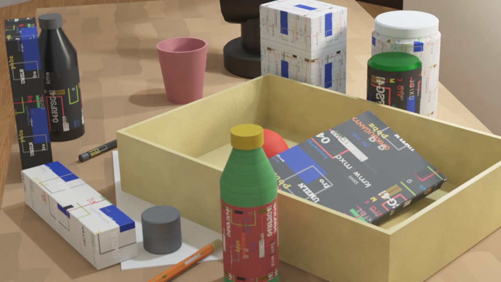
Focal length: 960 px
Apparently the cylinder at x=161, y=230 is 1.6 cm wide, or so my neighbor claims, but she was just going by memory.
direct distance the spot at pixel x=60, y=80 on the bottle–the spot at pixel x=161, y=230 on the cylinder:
35.2 cm
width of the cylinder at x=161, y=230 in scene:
4 cm
